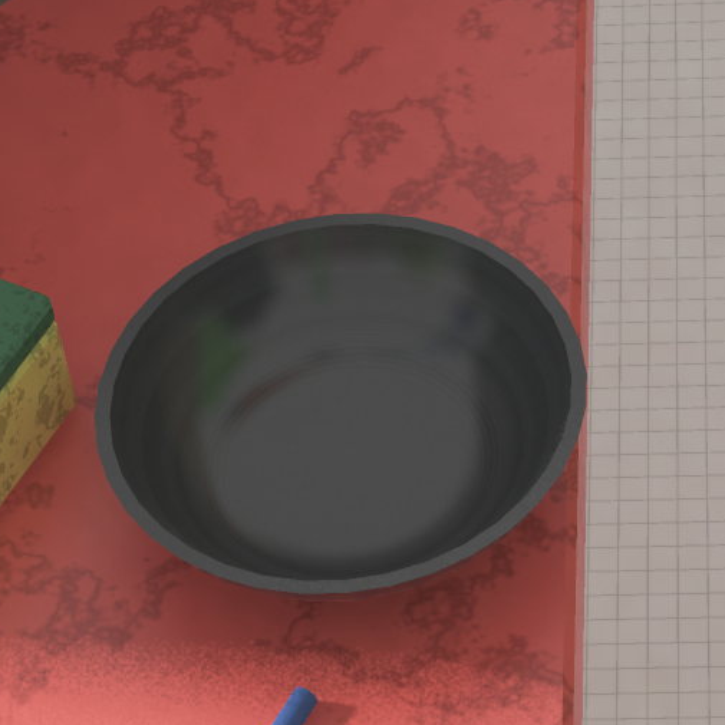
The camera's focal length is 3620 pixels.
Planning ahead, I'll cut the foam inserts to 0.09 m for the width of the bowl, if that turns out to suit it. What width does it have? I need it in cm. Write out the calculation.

Depth ≈ 69.3 cm
Edges: (96, 407), (585, 407)
Span in the image = 585 − 96 = 489 px
Actual span = depth × span in the image ÷ focal length = 69.3 × 489 ÷ 3620 = 9.4 cm
